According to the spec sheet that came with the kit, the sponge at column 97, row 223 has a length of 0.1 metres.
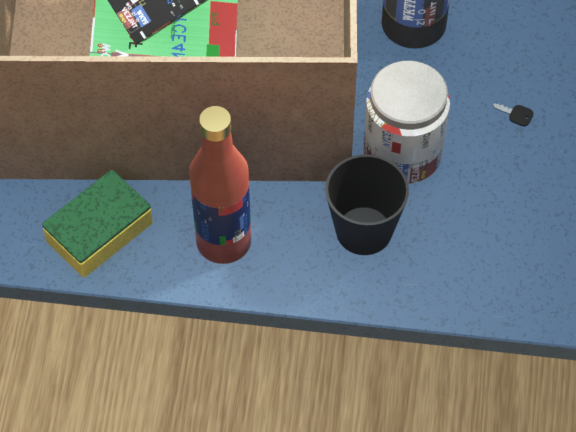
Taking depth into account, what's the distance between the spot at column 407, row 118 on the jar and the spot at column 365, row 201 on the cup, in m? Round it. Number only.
0.1

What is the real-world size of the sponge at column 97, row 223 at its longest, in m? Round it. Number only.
0.1

